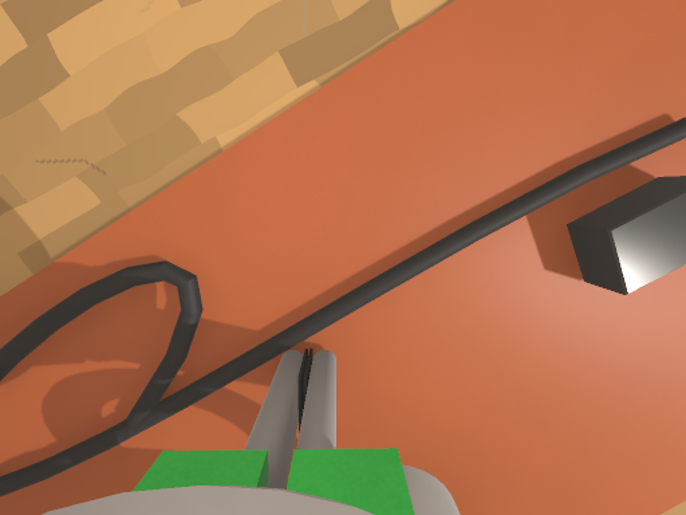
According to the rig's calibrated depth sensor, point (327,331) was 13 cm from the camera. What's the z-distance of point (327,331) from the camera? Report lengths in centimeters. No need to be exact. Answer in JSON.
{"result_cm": 13}

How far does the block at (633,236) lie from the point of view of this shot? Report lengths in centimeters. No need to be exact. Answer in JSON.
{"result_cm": 11}

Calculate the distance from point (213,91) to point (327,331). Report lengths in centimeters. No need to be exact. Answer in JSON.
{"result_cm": 10}

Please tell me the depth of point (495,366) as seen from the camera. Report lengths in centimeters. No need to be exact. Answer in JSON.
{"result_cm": 14}

